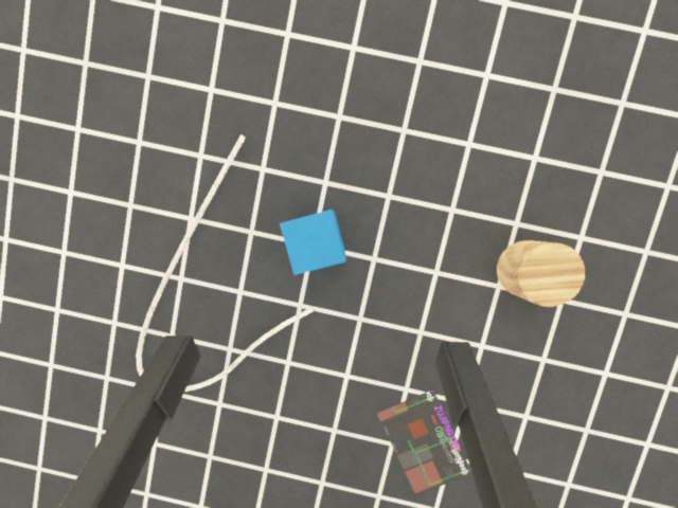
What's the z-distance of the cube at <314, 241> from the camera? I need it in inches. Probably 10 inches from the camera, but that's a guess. 8 inches
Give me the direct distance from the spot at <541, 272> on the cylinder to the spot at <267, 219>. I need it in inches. 8 inches
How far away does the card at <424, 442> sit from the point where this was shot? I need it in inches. 10 inches
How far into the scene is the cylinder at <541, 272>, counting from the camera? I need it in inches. 8 inches
